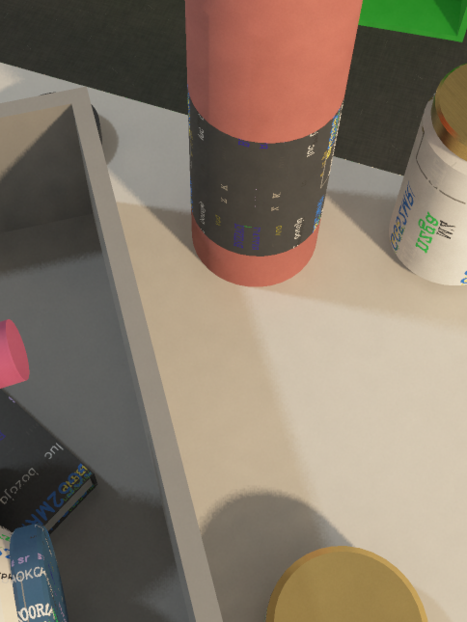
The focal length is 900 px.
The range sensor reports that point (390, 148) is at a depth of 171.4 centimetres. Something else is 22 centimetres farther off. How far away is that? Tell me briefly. That comes to 193.4 centimetres.
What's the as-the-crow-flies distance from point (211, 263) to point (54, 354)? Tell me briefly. I get 12 centimetres.
